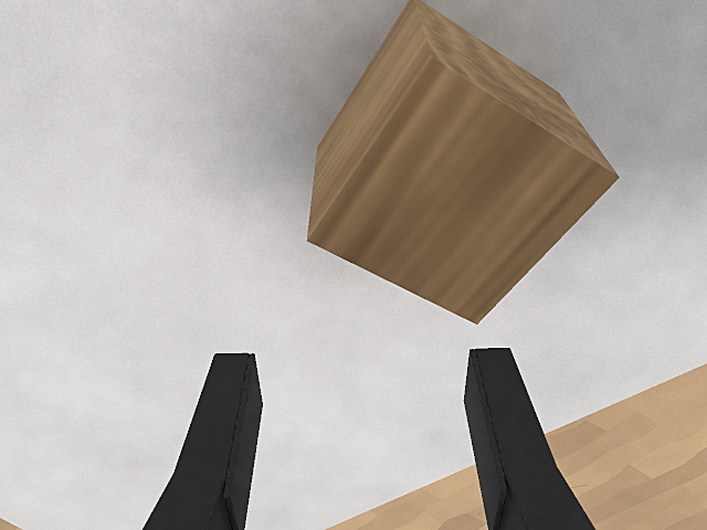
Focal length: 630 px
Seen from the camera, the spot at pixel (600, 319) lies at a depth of 0.22m.
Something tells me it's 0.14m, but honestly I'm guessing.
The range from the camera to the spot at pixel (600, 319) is 0.22m.
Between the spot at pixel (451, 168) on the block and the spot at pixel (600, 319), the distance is 0.12m.
